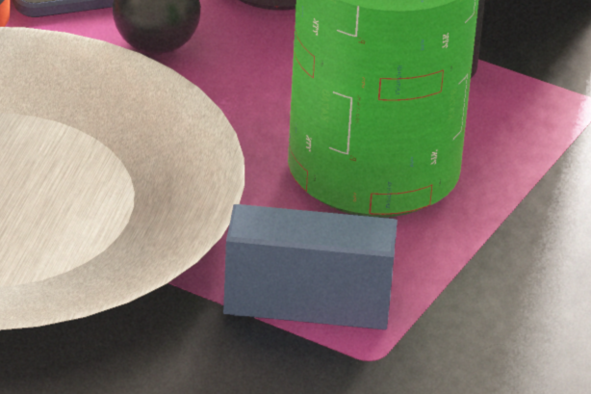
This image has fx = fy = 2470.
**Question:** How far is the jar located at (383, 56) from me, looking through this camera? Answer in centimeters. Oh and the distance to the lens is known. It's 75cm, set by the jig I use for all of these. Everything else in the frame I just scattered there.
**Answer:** Based on your figure, 75cm.

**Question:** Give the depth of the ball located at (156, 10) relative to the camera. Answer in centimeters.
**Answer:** It's 84cm away.

